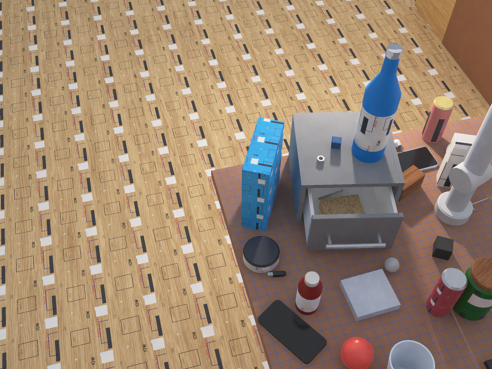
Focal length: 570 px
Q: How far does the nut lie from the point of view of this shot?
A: Looks like 1.32 m.
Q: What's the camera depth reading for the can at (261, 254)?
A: The can at (261, 254) sits about 1.3 m away.
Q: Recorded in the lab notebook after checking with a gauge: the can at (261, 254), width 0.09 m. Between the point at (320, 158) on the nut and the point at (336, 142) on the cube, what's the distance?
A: Straight line: 0.06 m.
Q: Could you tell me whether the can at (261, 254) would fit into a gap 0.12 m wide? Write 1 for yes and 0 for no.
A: 1
